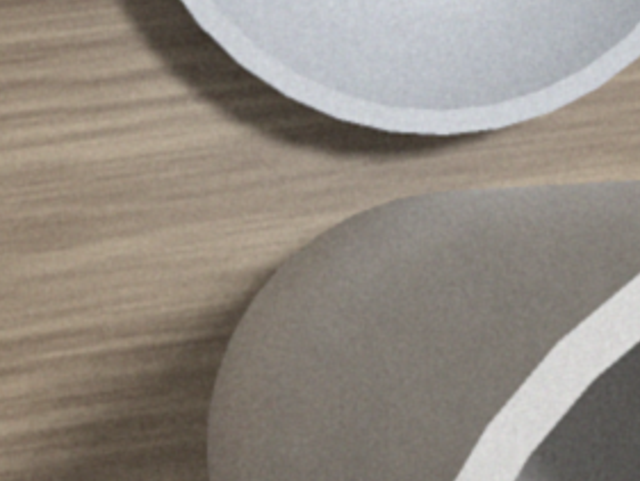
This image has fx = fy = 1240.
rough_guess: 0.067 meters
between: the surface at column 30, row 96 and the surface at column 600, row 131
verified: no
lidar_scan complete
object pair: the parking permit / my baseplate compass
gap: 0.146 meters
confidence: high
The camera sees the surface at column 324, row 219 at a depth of 0.176 meters.
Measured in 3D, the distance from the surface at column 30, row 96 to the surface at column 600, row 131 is 0.08 meters.
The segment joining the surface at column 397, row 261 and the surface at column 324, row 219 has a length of 0.054 meters.
